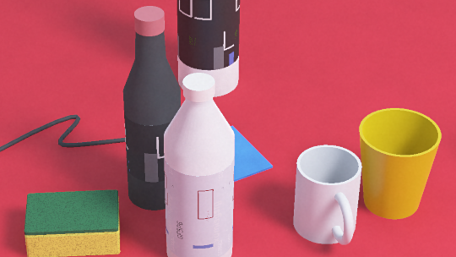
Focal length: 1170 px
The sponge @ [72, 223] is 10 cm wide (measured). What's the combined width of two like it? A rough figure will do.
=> 20 cm
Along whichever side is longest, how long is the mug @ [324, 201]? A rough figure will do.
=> about 11 cm
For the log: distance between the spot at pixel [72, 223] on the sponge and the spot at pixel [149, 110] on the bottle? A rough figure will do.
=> about 15 cm
